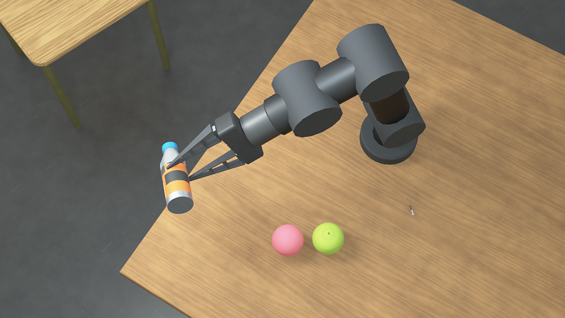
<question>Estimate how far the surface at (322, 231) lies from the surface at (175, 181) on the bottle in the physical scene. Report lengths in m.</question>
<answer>0.35 m.</answer>
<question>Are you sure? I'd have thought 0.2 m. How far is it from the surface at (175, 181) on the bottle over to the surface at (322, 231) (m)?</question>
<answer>0.35 m.</answer>
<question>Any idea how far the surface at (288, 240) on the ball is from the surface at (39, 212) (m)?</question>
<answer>1.35 m.</answer>
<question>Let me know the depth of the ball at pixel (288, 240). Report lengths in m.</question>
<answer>1.72 m.</answer>
